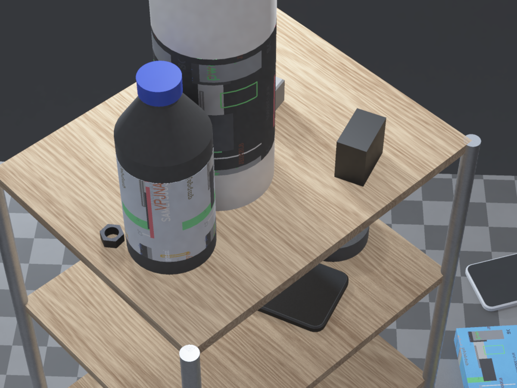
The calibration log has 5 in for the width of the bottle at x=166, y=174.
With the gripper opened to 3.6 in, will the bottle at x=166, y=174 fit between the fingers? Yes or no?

no

